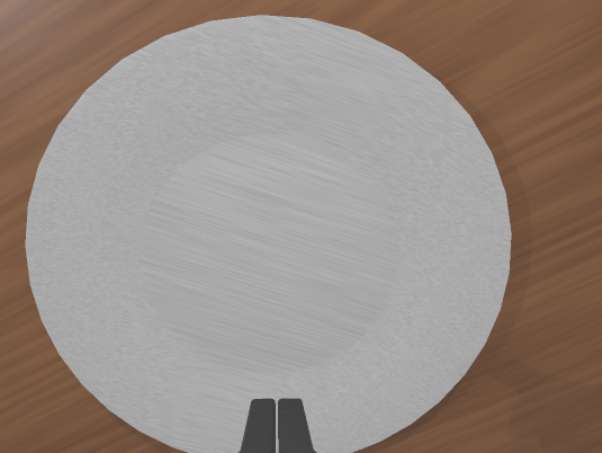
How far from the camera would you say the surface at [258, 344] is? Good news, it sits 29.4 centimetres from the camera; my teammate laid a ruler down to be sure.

29.4 centimetres

